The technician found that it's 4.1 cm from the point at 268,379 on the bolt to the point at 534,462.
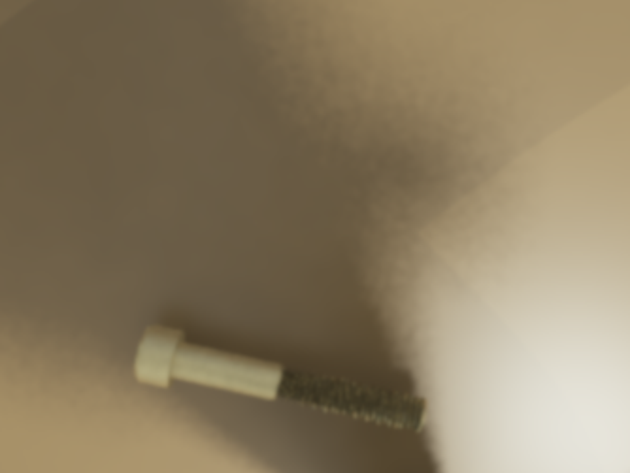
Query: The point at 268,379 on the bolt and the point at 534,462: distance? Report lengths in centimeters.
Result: 4.1 cm
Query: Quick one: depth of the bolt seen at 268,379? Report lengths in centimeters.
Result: 8.7 cm
